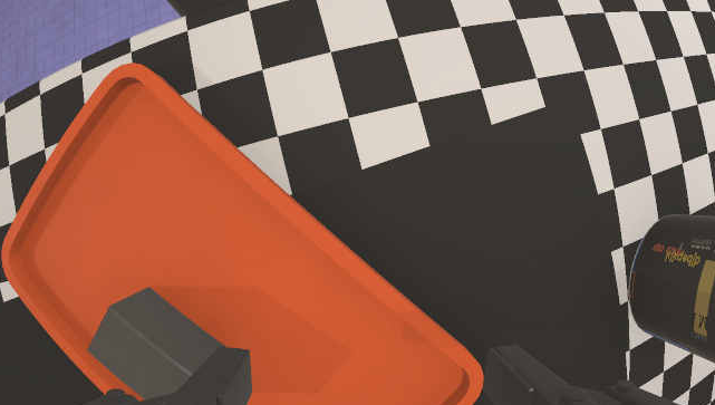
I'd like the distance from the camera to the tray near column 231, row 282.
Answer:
15 centimeters.
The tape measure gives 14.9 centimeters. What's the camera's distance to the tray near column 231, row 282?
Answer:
14.9 centimeters.
